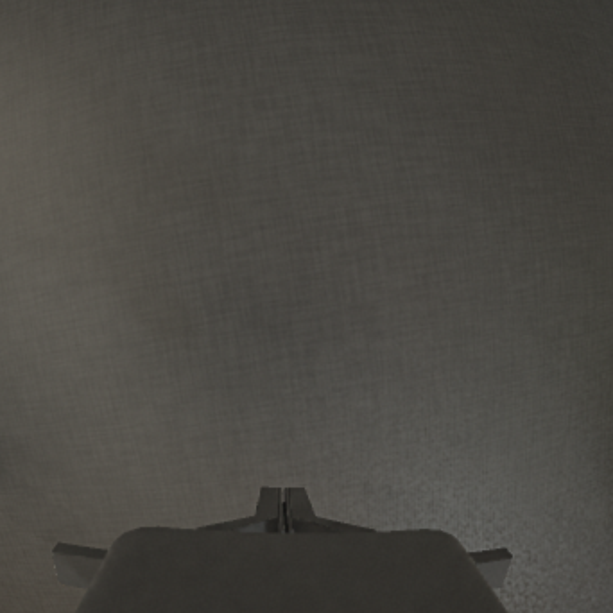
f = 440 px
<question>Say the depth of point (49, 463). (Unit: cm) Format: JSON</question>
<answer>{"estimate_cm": 18.8}</answer>
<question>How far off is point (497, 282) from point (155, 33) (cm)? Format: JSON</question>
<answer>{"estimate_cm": 20.5}</answer>
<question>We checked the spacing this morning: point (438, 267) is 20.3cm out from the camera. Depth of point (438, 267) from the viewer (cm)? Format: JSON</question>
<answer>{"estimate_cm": 20.3}</answer>
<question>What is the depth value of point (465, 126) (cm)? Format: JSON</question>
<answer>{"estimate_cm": 19.9}</answer>
